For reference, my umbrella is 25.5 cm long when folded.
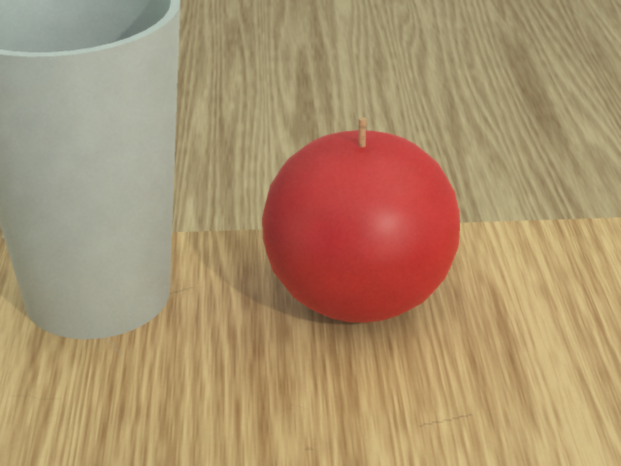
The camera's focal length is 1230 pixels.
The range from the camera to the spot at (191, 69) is 251.5 cm.
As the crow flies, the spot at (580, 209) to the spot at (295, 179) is 169.3 cm.
